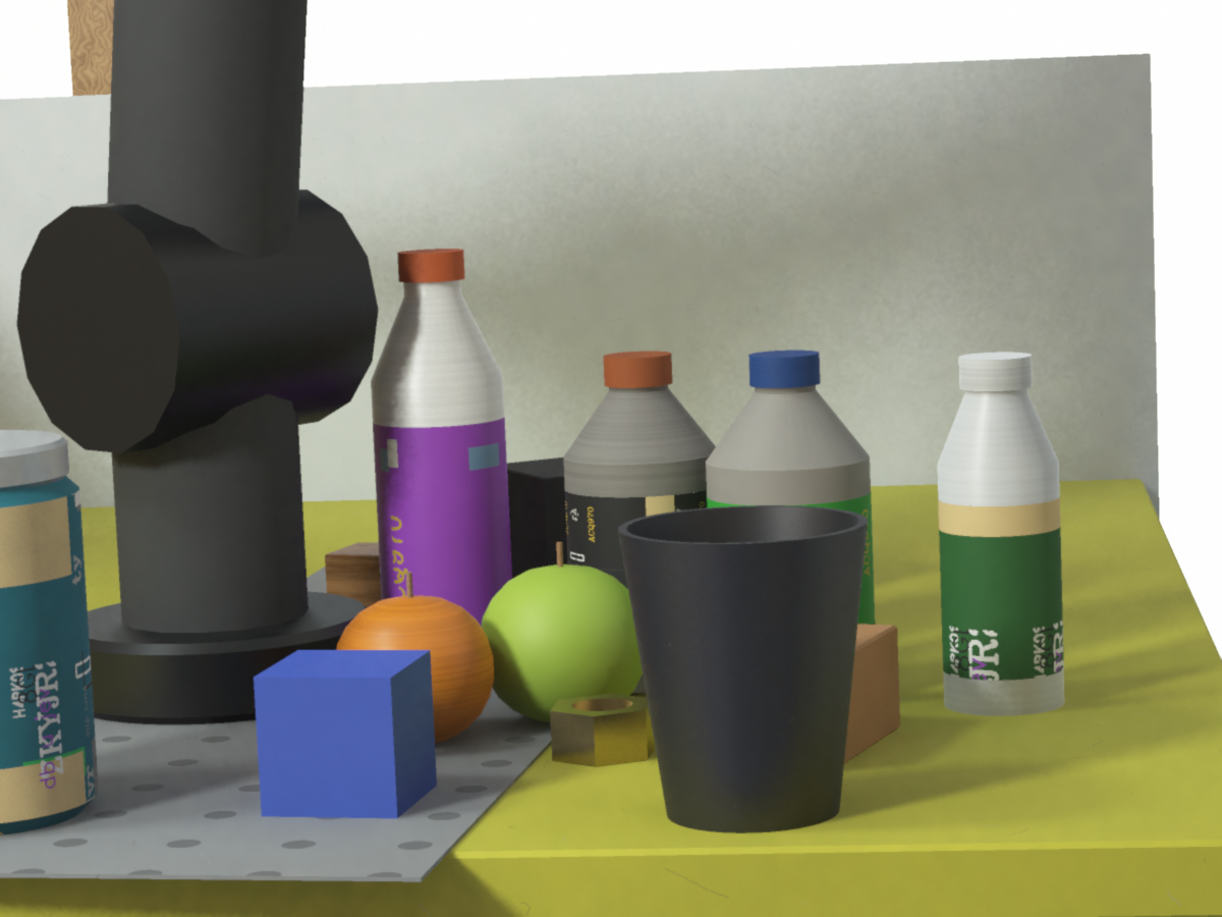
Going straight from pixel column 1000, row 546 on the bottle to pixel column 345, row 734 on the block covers 29.7 centimeters.
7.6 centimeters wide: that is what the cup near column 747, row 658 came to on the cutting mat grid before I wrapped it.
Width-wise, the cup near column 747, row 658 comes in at 7.6 centimeters.
